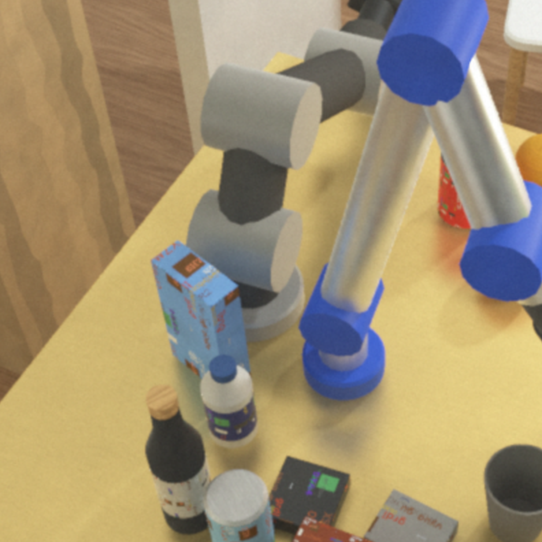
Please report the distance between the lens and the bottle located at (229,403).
1.31 m
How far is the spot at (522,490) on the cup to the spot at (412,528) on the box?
0.13 m
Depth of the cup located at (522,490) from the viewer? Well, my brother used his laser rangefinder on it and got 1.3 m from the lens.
1.3 m
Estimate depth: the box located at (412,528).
1.26 m
